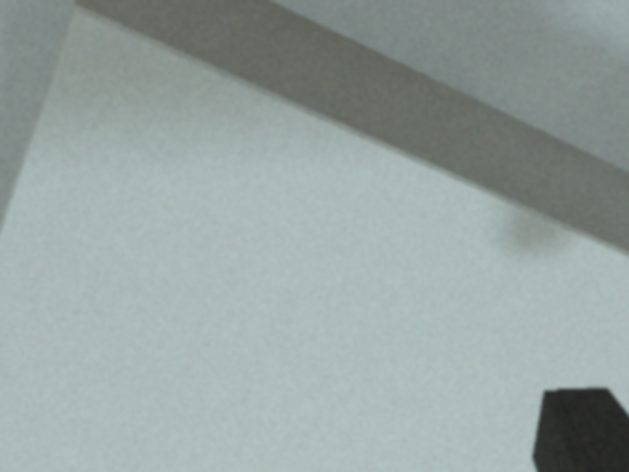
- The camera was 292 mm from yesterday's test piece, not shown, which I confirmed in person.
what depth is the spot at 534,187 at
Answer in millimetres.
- approx. 182 mm
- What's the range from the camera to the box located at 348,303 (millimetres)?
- approx. 180 mm
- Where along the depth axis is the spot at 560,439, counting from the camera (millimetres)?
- approx. 134 mm
